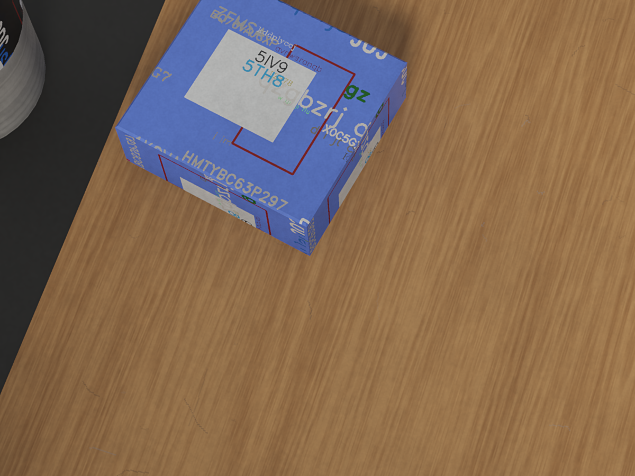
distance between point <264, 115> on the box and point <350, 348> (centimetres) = 8.4
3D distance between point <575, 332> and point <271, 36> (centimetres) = 14.5
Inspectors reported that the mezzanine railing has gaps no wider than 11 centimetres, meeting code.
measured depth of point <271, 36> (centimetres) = 54.9
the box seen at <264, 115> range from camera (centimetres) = 53.9
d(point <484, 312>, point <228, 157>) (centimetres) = 10.1
